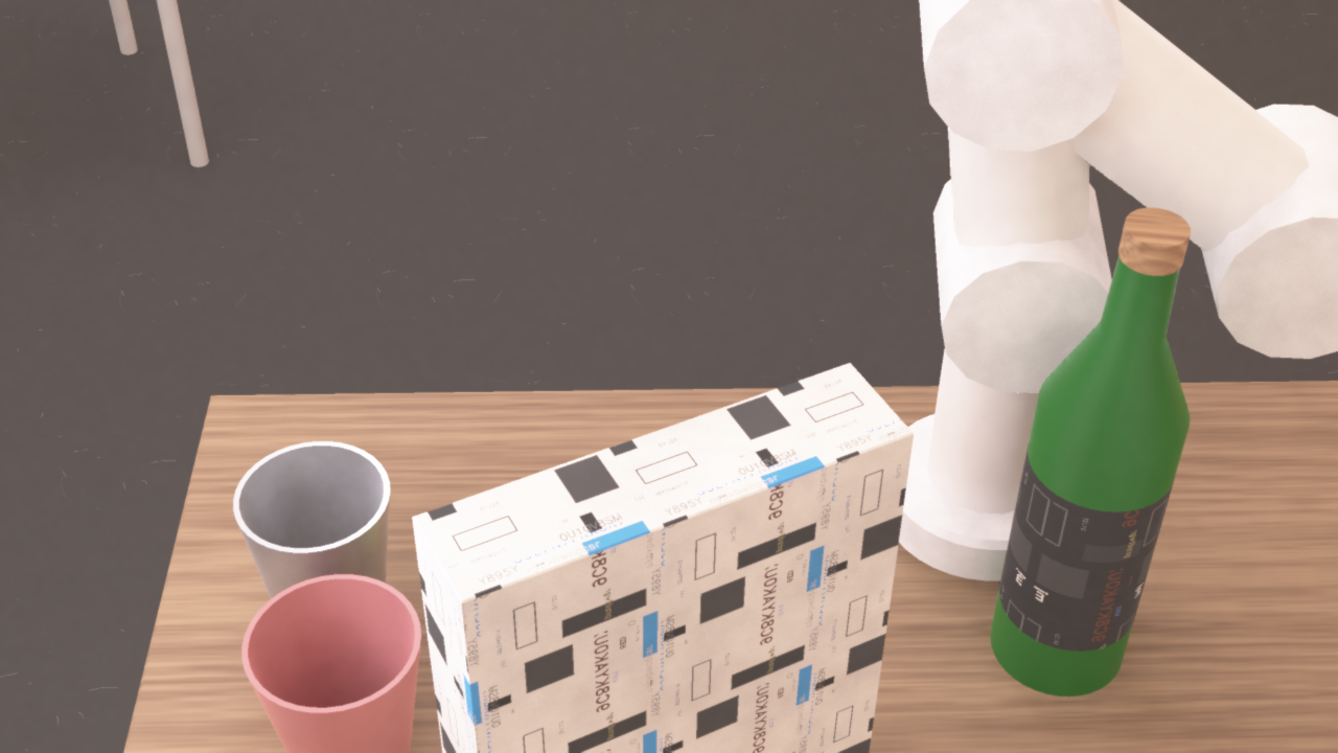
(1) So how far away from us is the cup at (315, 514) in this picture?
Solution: 101.5 centimetres or so.
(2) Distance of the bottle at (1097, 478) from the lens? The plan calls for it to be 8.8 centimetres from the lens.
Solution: Somewhere near 87.1 centimetres.
